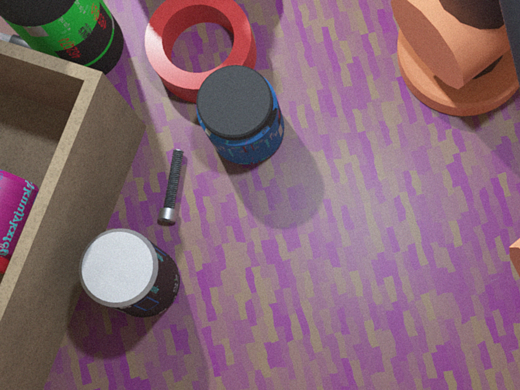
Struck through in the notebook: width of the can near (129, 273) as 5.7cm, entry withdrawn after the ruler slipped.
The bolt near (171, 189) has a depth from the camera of 100.4cm.
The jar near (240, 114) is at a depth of 92.9cm.
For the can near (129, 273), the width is 7.1cm.
